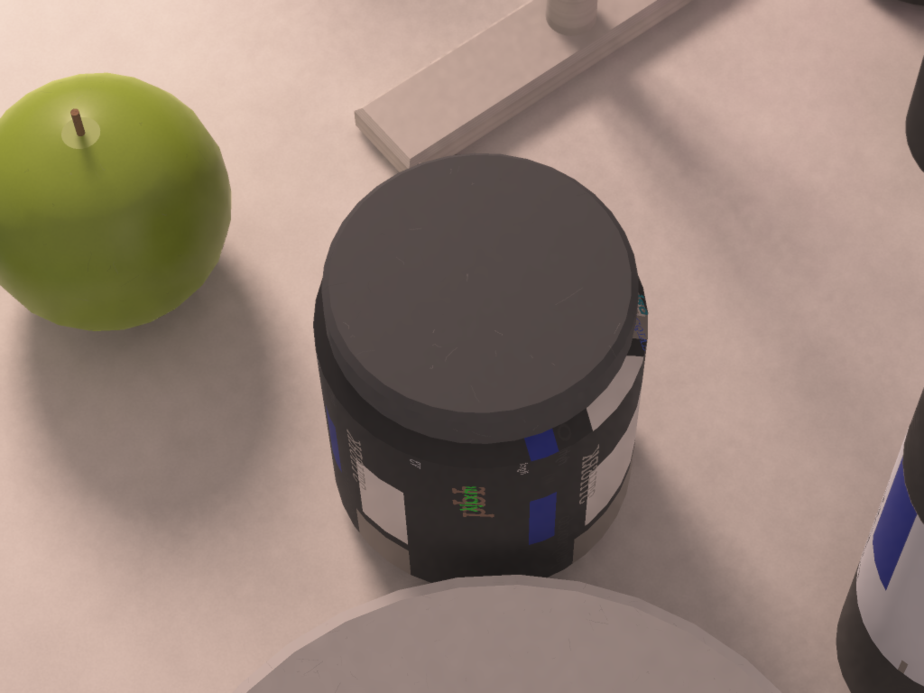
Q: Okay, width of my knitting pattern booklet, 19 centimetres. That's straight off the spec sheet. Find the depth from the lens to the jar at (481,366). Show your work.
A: True size ~ 8.6 cm
Edge pixels: (320, 374), (644, 358)
Size in the image = sqrt((644 - 320)**2 + (374 - 358)**2) = 324 px
Focal length ~ 2090 px
Depth = focal length * true size / size in the image = 2090 * 8.6 / 324 = 55.5 cm
